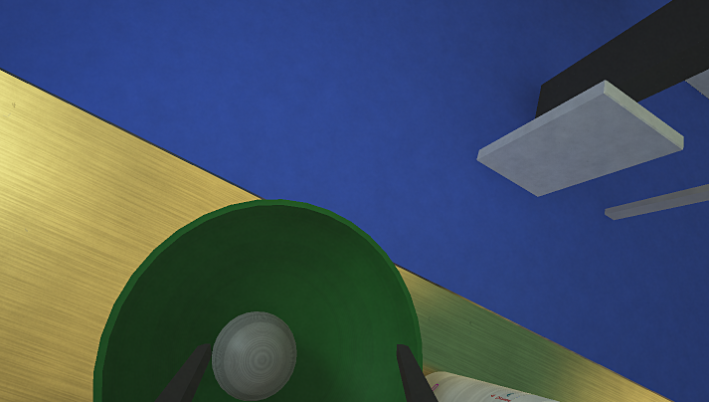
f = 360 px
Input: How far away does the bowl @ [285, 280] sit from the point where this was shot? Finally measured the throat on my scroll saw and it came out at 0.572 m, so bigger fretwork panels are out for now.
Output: Maybe 0.201 m.
